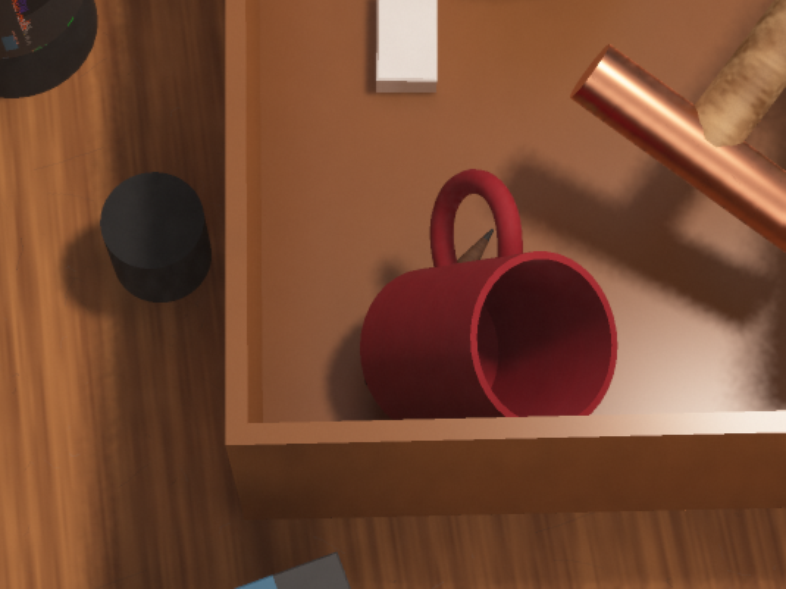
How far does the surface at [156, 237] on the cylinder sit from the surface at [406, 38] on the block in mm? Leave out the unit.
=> 154
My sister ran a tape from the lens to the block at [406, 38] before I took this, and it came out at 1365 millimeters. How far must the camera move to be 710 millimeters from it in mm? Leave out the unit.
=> 655
